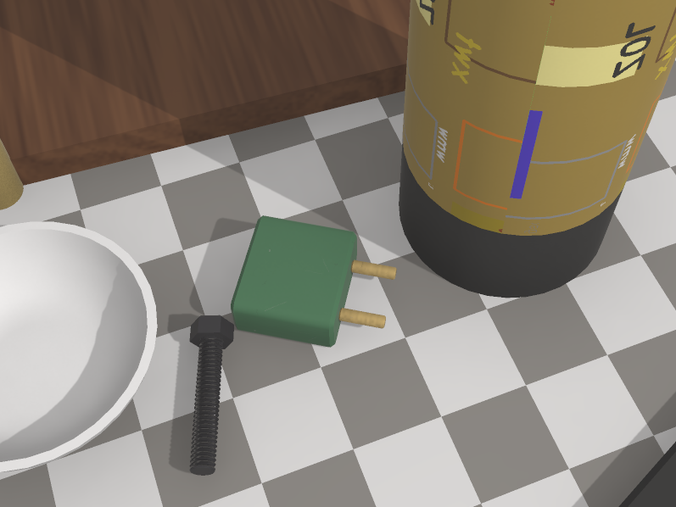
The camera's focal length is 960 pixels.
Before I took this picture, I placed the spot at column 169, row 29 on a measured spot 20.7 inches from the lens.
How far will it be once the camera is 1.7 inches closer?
19 inches
